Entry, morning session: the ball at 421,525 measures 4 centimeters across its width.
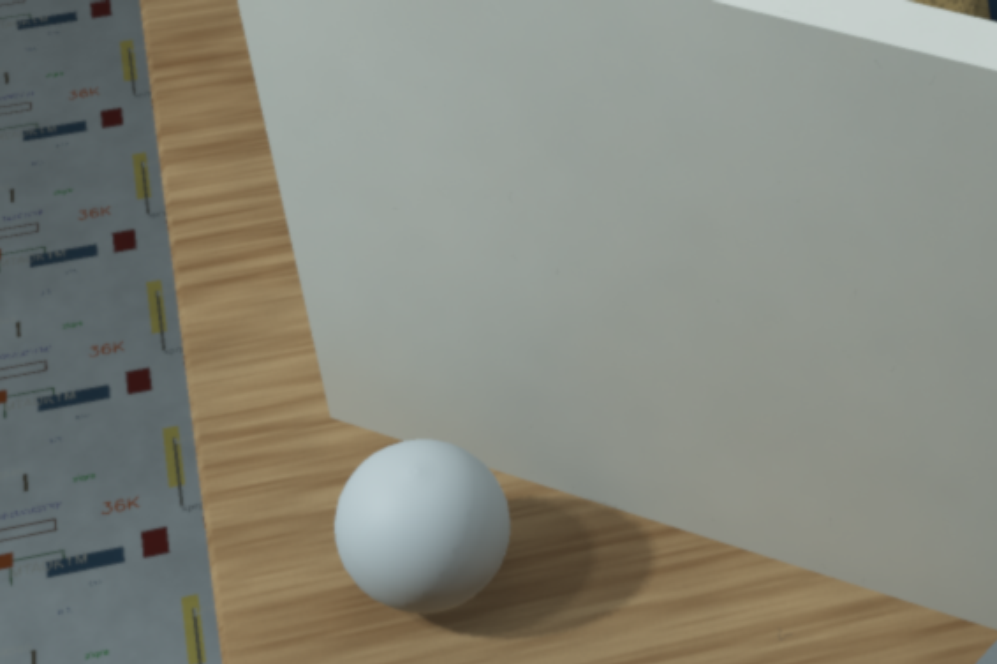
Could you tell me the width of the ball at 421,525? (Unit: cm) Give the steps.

Physical span: about 4.0 cm (given)
Answer: 4.0 cm
